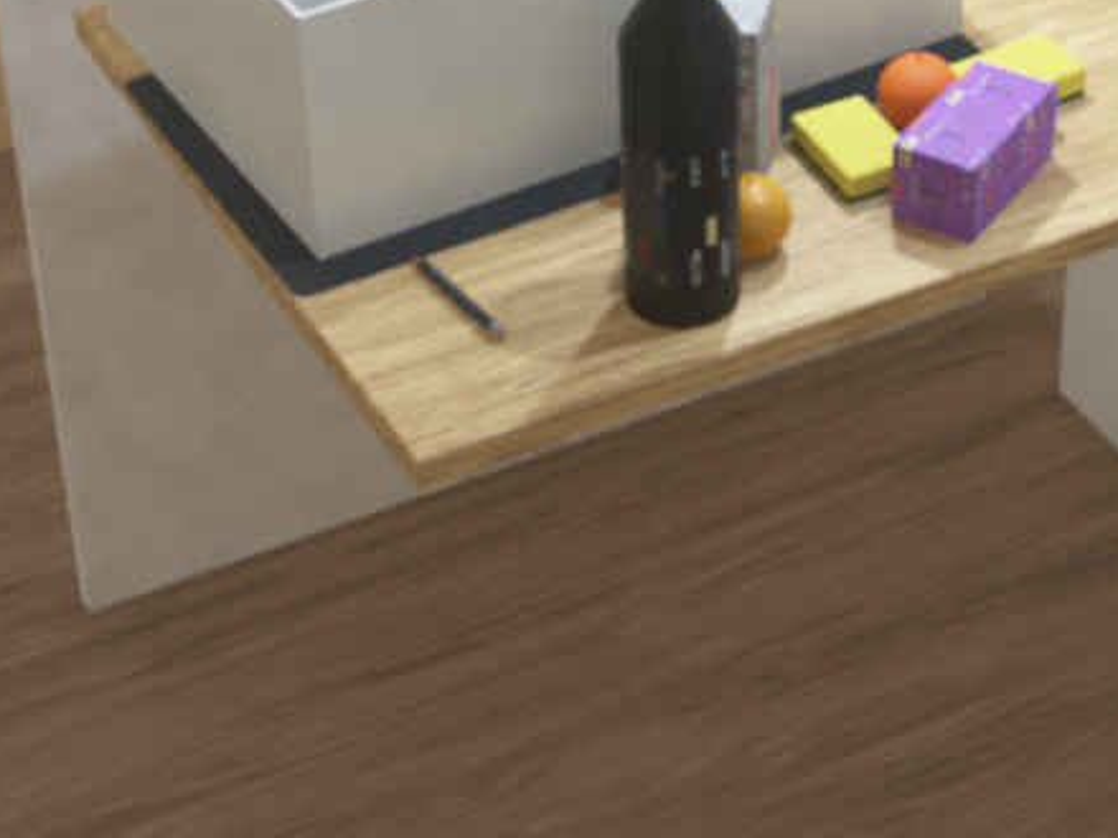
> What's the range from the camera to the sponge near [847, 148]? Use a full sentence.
Seen from the camera, the sponge near [847, 148] lies at a depth of 2.77 m.
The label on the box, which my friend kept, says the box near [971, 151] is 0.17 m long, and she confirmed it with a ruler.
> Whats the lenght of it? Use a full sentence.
The overall length of the box near [971, 151] works out to 0.17 m.
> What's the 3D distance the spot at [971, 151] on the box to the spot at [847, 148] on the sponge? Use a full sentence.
Taking depth into account, the spot at [971, 151] on the box and the spot at [847, 148] on the sponge are 0.13 m apart.
